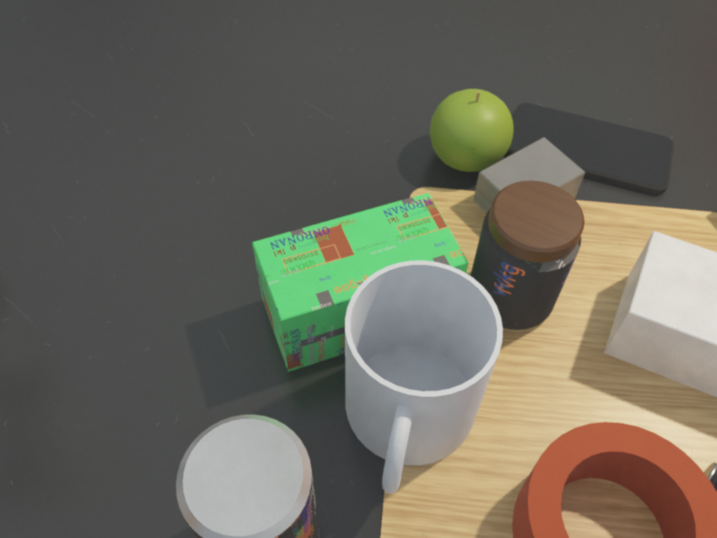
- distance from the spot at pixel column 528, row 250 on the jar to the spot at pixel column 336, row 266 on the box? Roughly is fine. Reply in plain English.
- roughly 13cm
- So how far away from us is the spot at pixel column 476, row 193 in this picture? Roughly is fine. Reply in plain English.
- About 60cm.
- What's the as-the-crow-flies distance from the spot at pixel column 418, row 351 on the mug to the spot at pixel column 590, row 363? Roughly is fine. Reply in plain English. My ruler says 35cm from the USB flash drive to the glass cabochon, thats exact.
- Looks like 13cm.
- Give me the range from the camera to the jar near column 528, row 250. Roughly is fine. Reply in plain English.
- Approximately 46cm.
